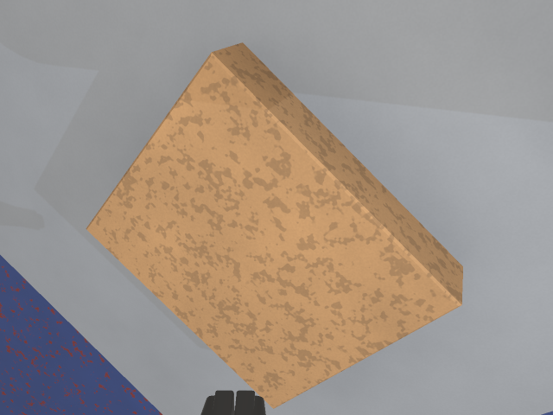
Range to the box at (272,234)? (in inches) Approx. 6.4 inches.
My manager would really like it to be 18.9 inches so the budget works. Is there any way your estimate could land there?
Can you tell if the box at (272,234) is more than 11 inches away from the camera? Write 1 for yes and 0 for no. 0
